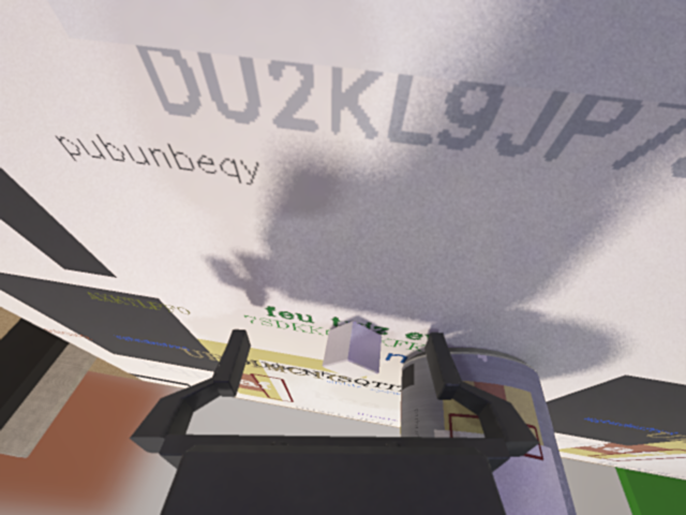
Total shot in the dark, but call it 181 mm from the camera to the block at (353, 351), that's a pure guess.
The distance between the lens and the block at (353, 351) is 131 mm.
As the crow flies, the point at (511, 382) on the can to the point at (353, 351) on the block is 75 mm.
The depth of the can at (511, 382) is 129 mm.
